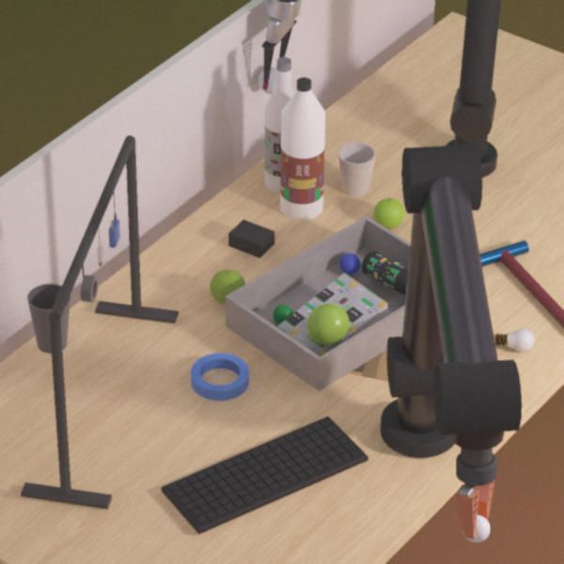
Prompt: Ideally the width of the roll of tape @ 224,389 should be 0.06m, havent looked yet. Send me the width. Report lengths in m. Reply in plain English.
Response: Probably around 0.11 metres.

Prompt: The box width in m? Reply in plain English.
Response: 0.09 metres or so.

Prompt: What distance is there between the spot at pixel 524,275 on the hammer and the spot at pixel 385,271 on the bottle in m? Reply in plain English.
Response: Estimated: 0.28 metres.

